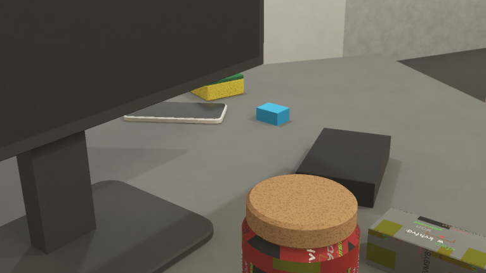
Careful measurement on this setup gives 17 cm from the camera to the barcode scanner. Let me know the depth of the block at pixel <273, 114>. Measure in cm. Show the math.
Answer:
Actual size: about 4.7 cm
Edges: (256, 110), (288, 118)
Size in pixels = sqrt((288 - 256)^2 + (118 - 110)^2) = 33 px
Focal length: about 570 px
Distance = focal length * actual size / size in pixels = 570 * 4.7 / 33 = 81.2 cm
